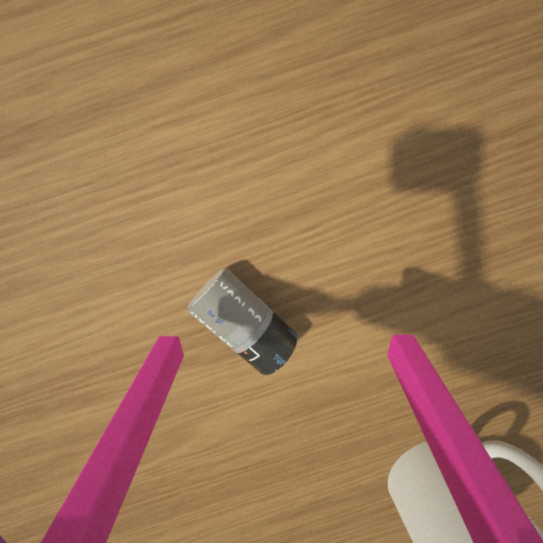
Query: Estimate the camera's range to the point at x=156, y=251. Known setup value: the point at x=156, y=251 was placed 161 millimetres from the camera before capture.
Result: 161 millimetres
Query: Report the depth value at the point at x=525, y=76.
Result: 152 millimetres
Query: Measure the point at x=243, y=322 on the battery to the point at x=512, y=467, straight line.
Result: 285 millimetres
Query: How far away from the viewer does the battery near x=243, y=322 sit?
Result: 143 millimetres
